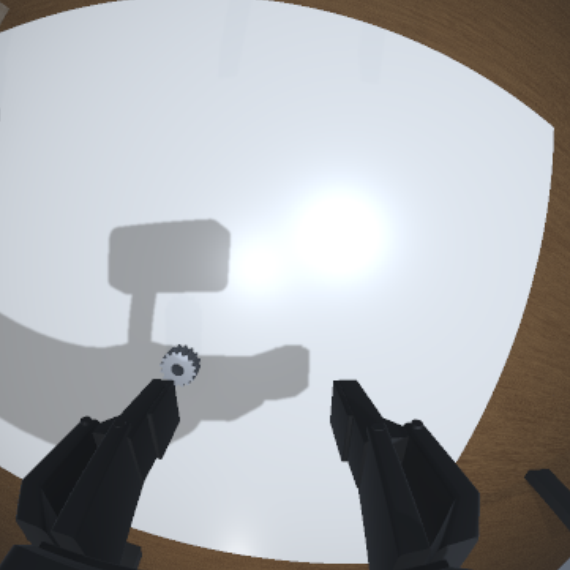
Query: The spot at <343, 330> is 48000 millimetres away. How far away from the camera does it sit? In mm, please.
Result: That 48000 millimetres doesn't fit this picture. I'd estimate 217 millimetres.
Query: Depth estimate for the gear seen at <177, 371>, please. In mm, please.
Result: Maybe 206 millimetres.
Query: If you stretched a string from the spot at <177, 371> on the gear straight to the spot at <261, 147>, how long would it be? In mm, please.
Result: 167 millimetres
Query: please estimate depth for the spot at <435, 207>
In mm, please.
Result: 207 millimetres.
